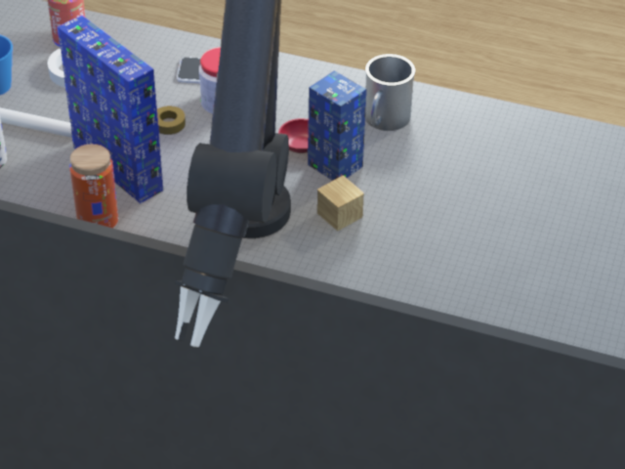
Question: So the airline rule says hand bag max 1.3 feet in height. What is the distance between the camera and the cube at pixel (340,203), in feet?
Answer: Approx. 8 feet

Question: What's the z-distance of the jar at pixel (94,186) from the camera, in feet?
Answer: Approx. 7.8 feet

